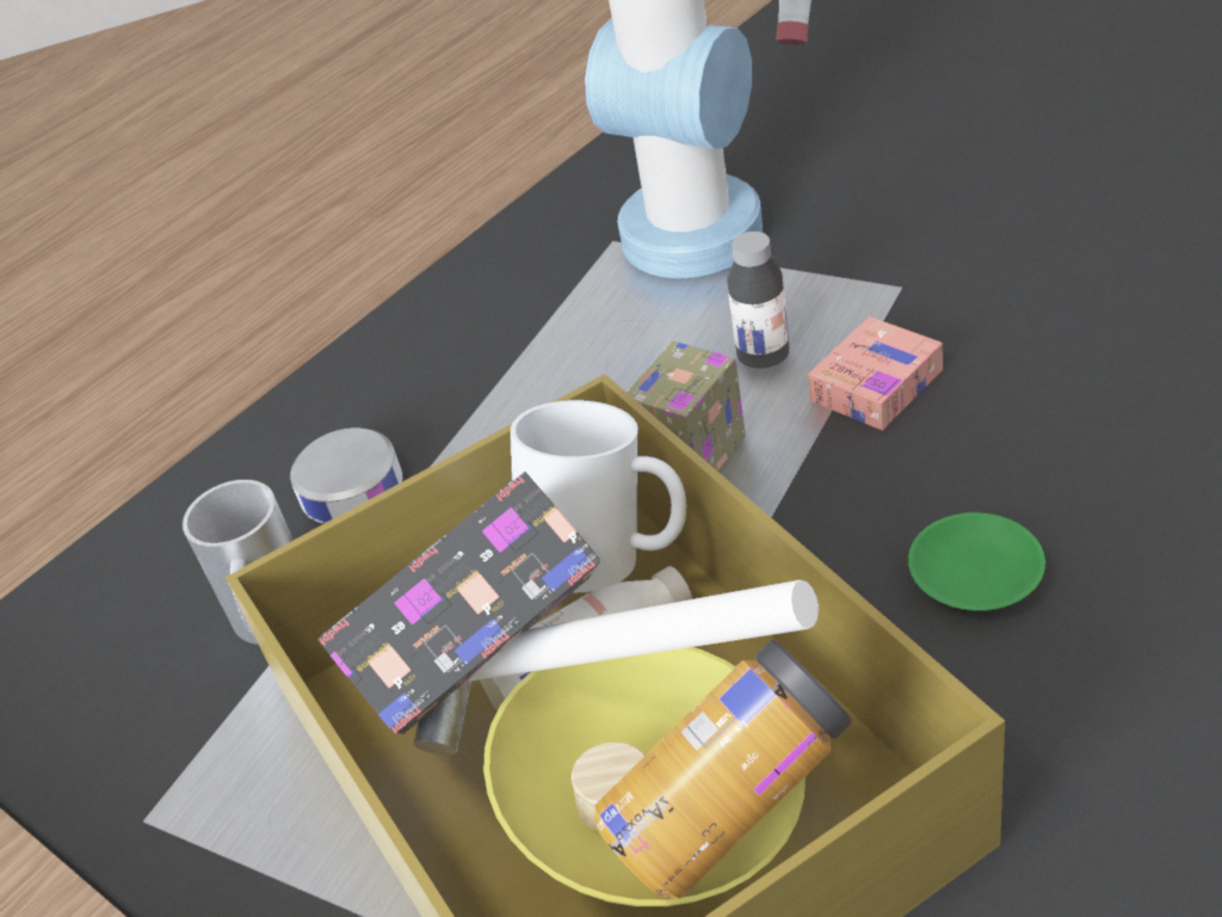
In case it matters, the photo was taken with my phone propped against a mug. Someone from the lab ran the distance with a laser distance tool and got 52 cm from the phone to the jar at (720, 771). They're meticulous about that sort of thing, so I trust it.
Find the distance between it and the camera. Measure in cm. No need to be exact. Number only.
52
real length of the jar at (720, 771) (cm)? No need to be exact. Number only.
10
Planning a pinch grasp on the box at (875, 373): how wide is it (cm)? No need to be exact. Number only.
7
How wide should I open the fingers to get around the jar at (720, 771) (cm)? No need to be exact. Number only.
5
